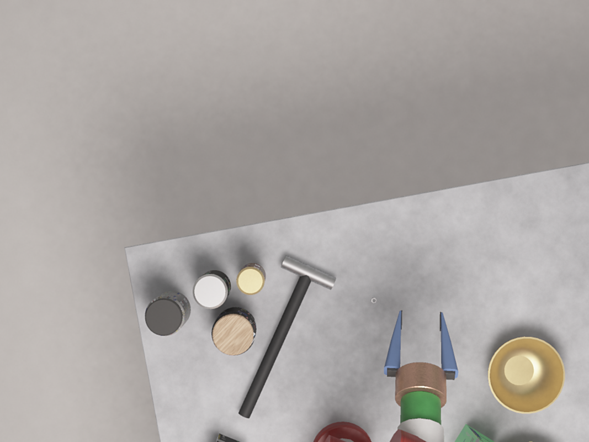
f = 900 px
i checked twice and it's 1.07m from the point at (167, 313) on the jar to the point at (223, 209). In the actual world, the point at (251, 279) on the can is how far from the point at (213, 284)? 0.07m.
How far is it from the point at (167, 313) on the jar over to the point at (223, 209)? 1.07m.
